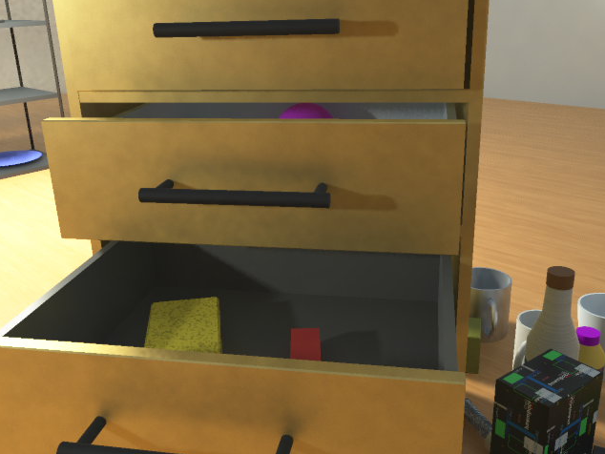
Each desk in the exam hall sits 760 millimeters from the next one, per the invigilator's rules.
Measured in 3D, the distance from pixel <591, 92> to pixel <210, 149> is 2800 millimeters.
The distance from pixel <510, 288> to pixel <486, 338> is 89 millimeters.
